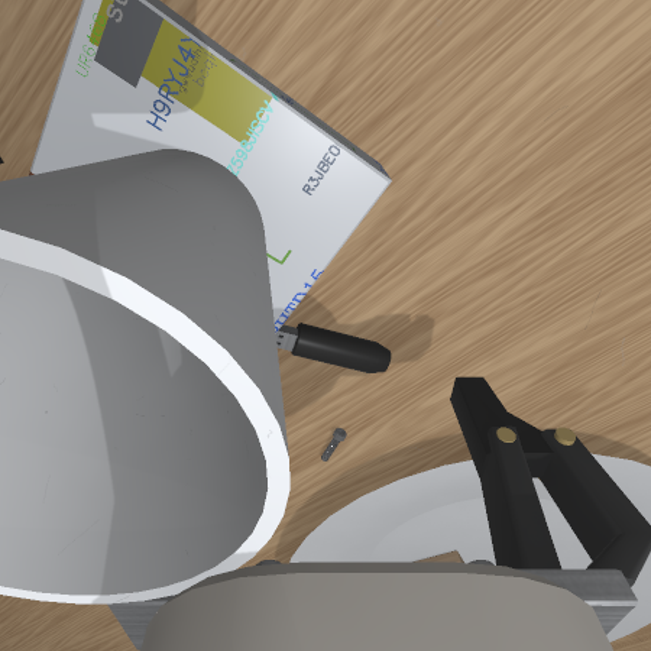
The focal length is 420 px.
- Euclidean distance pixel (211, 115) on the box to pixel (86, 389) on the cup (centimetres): 8
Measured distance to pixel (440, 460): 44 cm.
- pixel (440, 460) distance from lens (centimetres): 44
